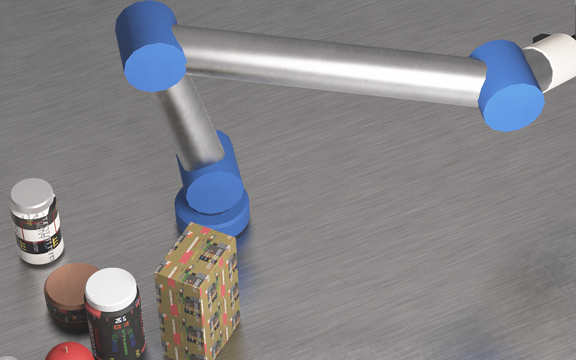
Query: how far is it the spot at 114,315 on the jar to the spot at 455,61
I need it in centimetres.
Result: About 54 cm.
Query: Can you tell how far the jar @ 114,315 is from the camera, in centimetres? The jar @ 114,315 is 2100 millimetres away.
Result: 210 cm from the camera.
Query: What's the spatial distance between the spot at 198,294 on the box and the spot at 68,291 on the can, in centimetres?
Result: Straight line: 25 cm.
